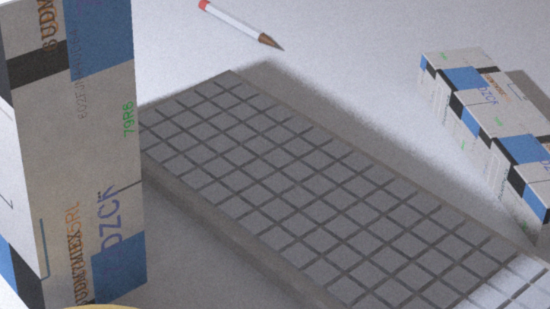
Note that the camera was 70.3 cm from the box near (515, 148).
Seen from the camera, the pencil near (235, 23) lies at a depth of 90.8 cm.
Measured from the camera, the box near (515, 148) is 70.3 cm away.
